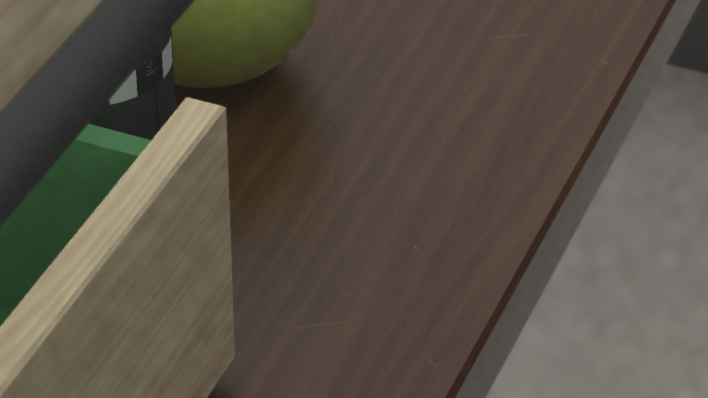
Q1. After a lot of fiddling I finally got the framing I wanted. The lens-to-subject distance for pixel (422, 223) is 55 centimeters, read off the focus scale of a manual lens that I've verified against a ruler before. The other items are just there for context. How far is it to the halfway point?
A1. 27.5 centimeters

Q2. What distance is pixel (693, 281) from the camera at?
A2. ~145.1 centimeters

